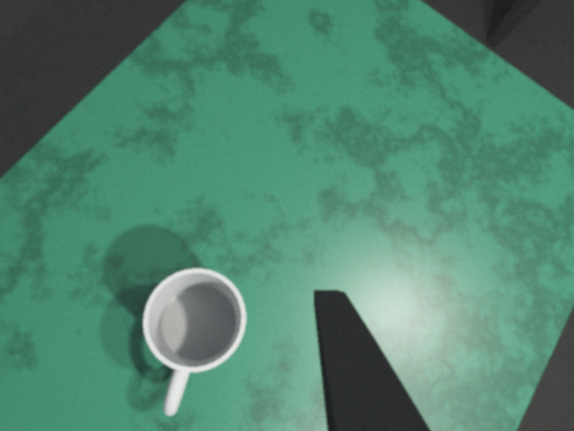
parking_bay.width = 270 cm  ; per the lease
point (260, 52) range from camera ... 50.4 cm.
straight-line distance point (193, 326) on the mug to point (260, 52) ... 30.4 cm.
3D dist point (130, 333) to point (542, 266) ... 43.4 cm.
